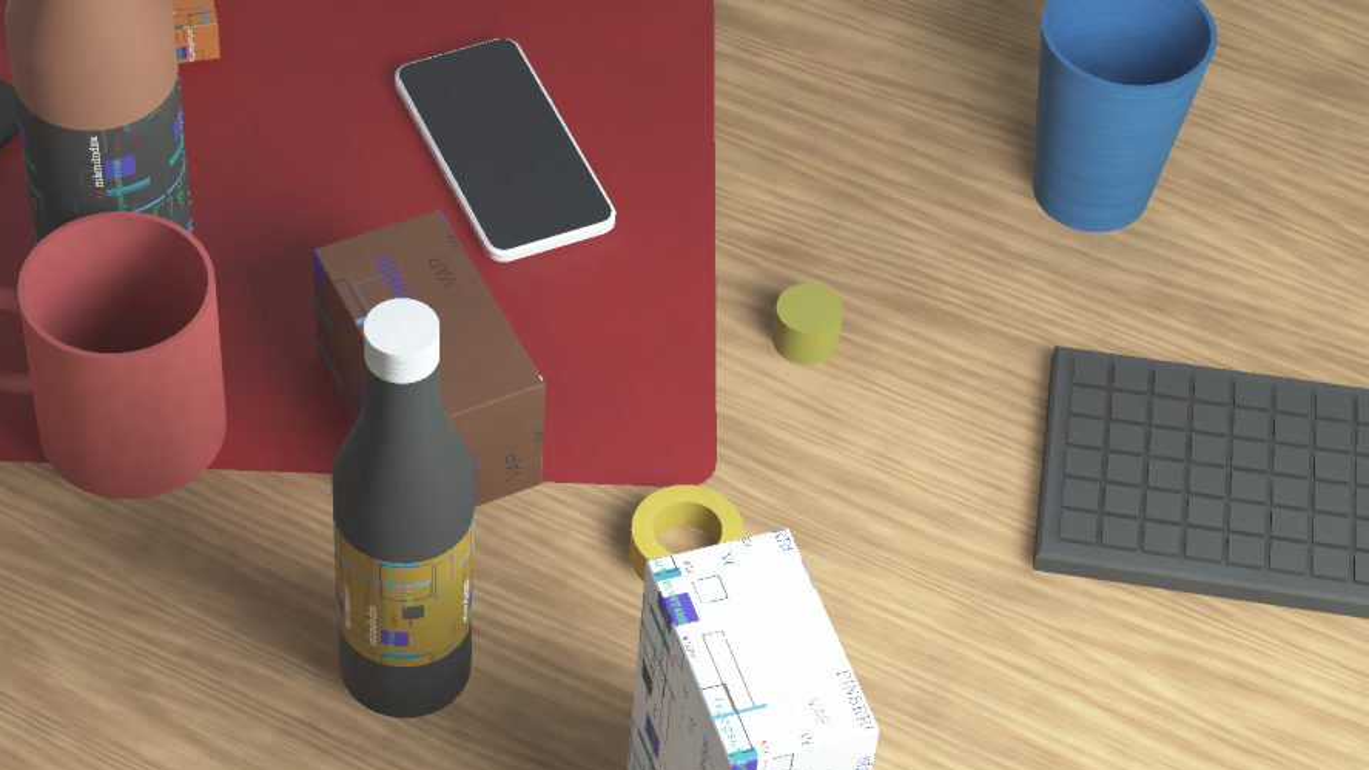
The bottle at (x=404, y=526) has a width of 0.2 feet.
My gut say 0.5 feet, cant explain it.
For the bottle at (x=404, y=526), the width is 0.2 feet.
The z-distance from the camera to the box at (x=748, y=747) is 4 feet.
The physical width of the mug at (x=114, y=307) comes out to 0.3 feet.
